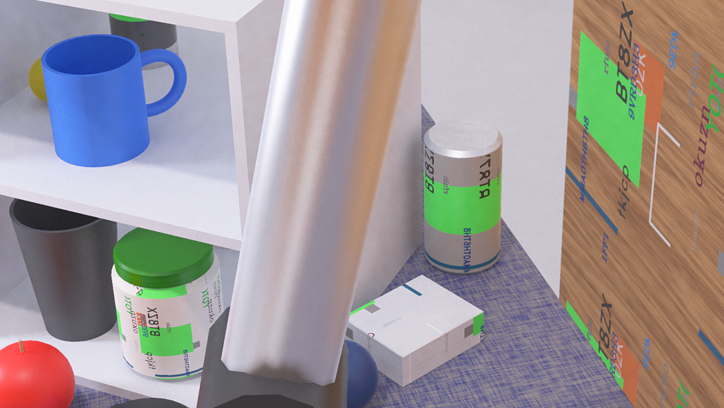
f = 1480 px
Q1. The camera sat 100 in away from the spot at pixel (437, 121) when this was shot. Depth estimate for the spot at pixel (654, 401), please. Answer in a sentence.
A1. That's 52.8 in.

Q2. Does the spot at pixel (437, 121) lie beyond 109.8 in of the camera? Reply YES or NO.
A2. NO

